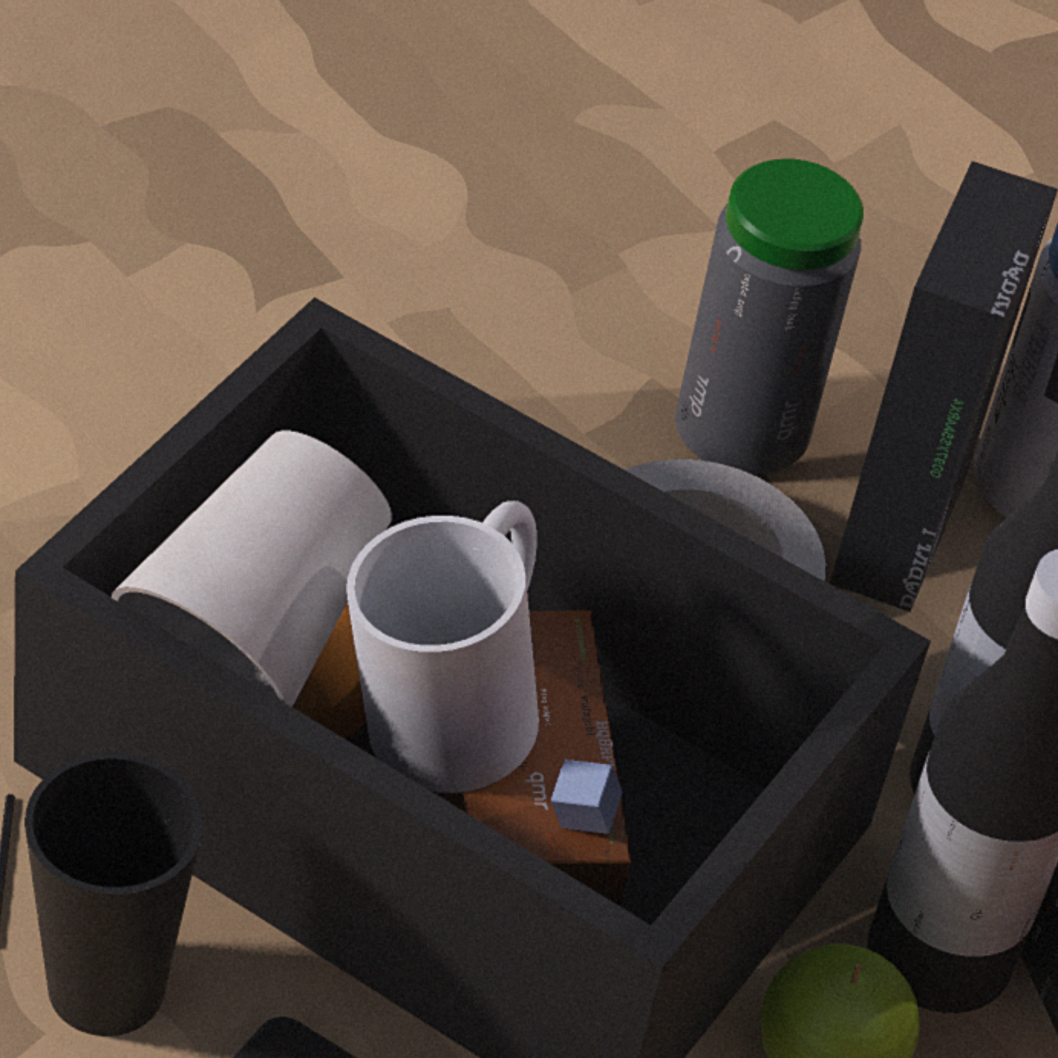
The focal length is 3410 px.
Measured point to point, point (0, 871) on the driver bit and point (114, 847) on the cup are 0.08 m apart.
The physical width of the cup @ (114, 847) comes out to 0.06 m.
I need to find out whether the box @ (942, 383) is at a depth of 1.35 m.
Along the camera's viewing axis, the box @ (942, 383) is 1.41 m out.
